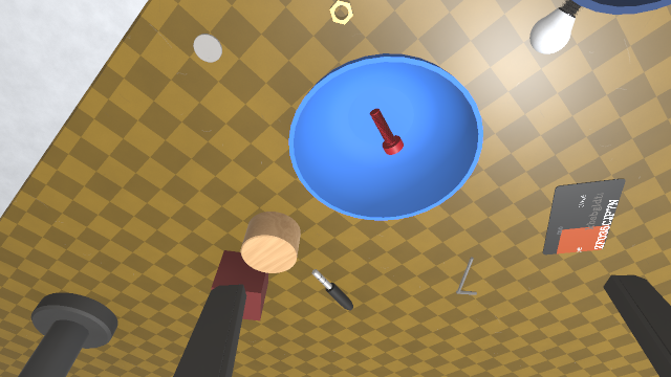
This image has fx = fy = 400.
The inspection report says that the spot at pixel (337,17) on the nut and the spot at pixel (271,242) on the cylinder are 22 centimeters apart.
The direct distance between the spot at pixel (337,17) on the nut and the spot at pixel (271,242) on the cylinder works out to 22 centimeters.
